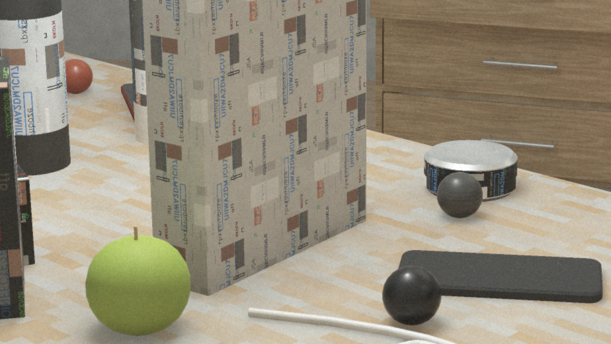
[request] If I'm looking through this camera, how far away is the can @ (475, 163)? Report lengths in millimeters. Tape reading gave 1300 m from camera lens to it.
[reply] Roughly 1337 mm. The 1300 m figure must have the wrong number or unit.
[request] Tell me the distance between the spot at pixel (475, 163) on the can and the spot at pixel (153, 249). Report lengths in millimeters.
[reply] Estimated: 386 mm.
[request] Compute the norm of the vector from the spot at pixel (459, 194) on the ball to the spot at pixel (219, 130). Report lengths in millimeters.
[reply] ~259 mm
